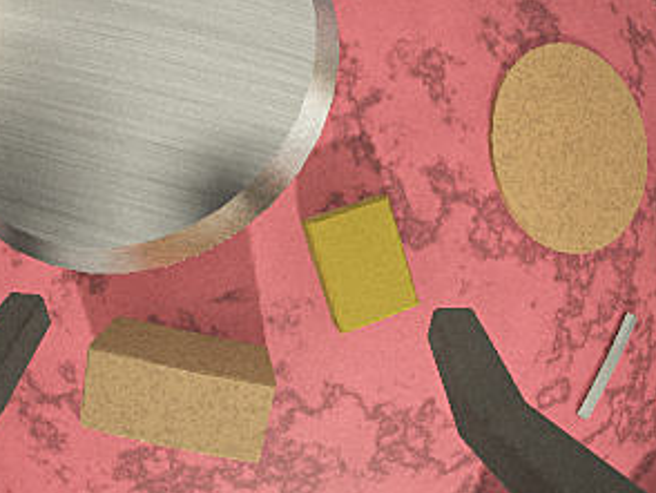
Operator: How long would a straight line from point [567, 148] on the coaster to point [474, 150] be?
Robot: approximately 4.9 cm
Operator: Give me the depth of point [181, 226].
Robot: approximately 6 cm
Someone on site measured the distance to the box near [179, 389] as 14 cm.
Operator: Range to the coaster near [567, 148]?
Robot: approximately 20.2 cm
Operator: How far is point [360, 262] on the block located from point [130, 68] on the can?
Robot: approximately 12.4 cm
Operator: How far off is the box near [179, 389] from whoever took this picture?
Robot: 14 cm
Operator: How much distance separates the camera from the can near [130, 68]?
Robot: approximately 5.7 cm
